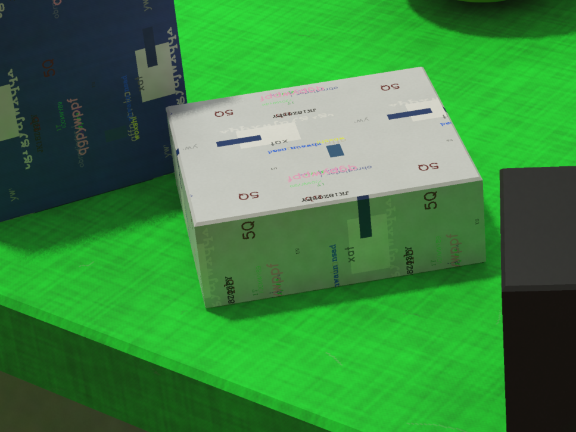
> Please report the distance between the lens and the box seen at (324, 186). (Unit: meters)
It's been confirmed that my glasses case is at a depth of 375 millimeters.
About 0.524 m from the camera.
